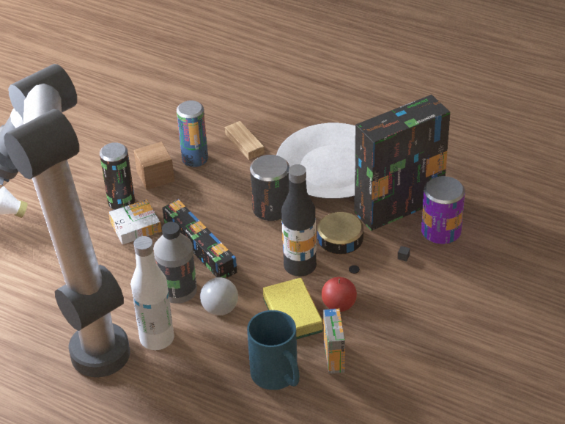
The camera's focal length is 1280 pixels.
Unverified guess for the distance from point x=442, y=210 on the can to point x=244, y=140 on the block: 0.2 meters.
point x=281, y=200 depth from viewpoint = 2.4 meters.
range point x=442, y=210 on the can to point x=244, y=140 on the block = 0.5 meters.
